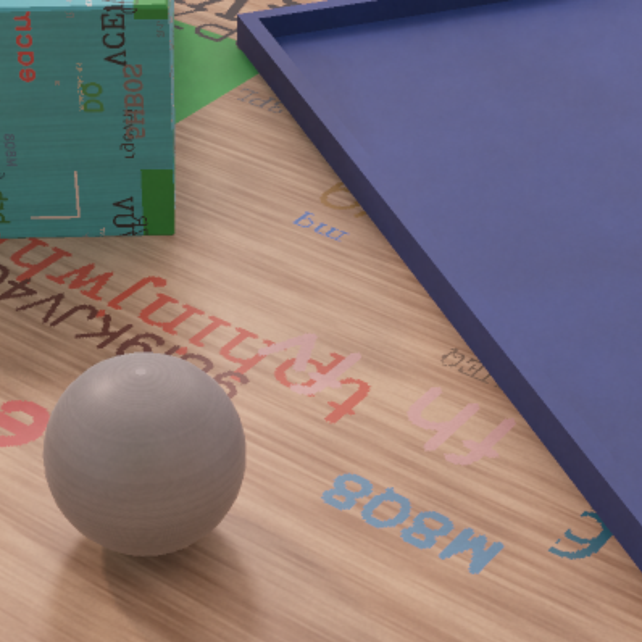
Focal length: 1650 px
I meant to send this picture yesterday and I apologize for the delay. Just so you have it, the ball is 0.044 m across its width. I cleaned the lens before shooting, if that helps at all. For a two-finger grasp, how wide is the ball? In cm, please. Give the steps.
Actual size = 4.4 cm, as given
So the width is 4.4 cm.
